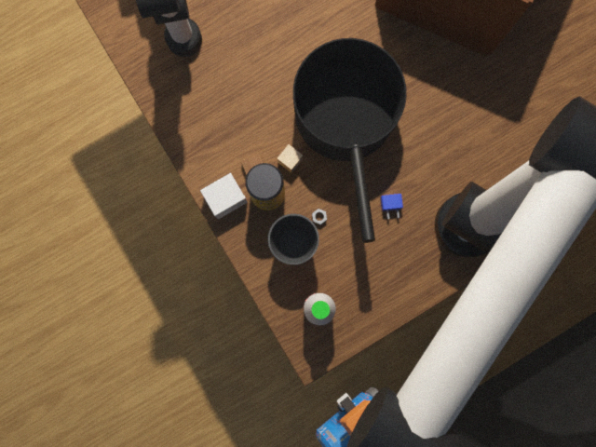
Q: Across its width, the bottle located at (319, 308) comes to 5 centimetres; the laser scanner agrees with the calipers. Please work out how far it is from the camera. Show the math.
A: Real size: about 5.0 cm (from the question)
Edges: (304, 309), (335, 309)
Apparent size = 335 - 304 = 31 px
Focal length: about 590 px
Depth = focal length * real size / apparent size = 590 * 5.0 / 31 = 95.2 cm
